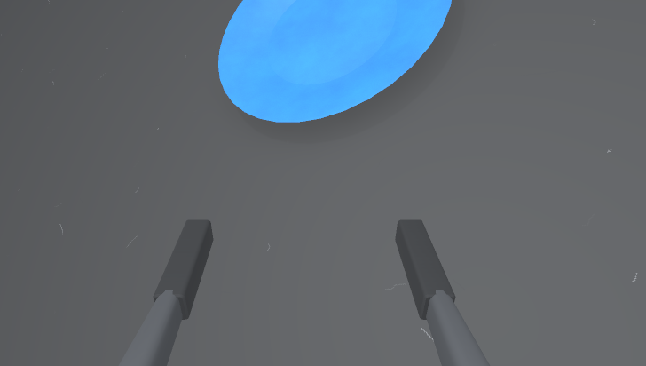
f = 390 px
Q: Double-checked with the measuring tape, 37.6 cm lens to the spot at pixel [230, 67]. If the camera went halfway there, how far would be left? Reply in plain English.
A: That would be 18.8 cm.
